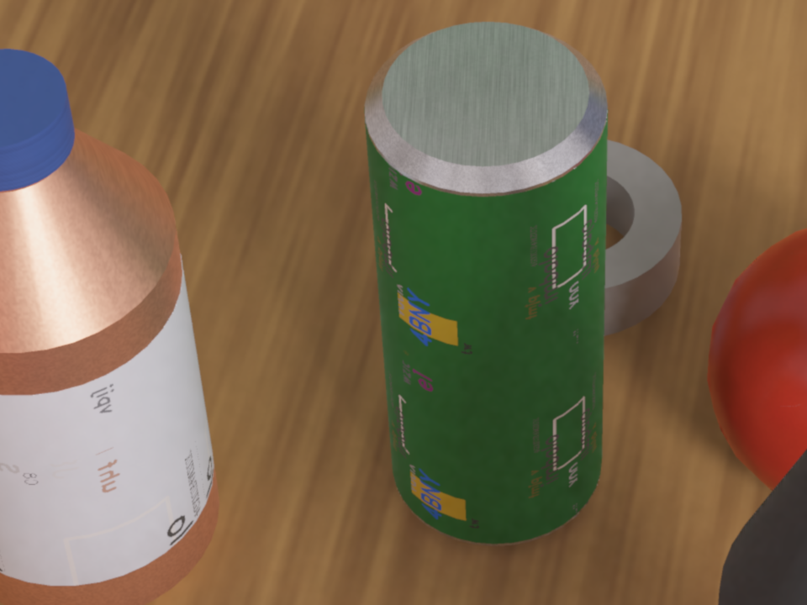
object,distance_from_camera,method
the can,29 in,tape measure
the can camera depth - 29 in
